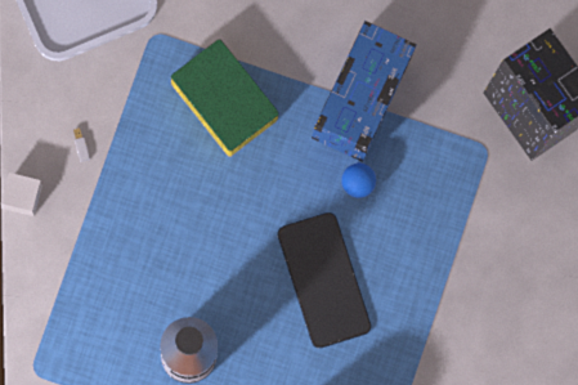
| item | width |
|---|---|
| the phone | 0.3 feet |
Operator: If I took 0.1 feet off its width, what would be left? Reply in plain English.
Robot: That would be 0.2 feet.
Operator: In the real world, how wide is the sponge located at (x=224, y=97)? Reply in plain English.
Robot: 0.3 feet
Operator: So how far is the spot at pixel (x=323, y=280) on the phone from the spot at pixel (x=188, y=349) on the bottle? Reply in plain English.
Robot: I get 1.1 feet.
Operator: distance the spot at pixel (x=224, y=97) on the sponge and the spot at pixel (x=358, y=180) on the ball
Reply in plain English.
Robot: 0.8 feet
